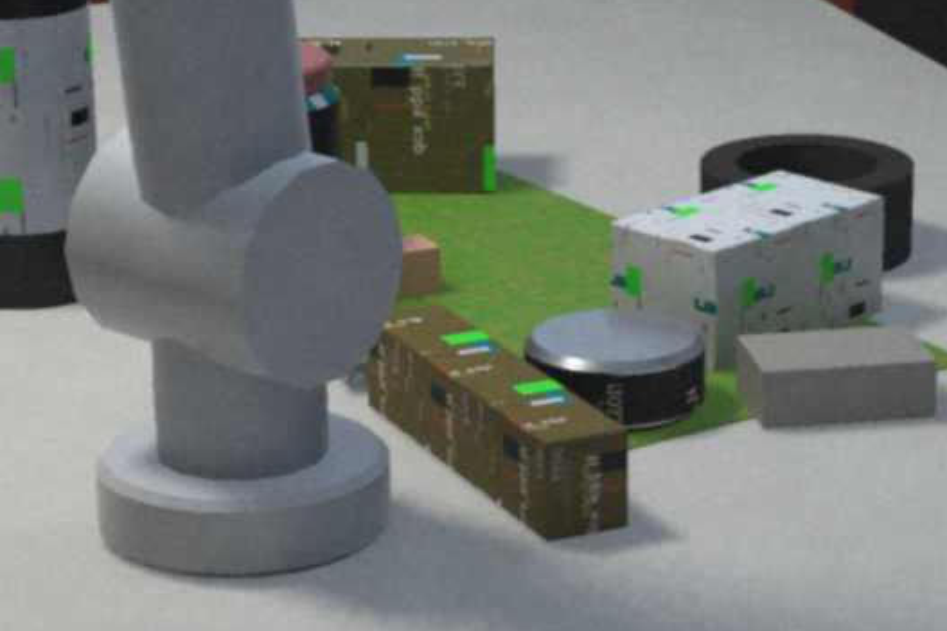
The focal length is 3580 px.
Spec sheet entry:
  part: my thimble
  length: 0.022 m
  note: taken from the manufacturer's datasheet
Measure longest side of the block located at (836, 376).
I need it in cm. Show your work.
Depth ≈ 167.4 cm
Edges: (737, 383), (938, 370)
Size in pixels = √((938 − 737)² + (383 − 370)²) = 201 px
True size = depth × size in pixels / focal length = 167.4 × 201 / 3580 = 9.4 cm
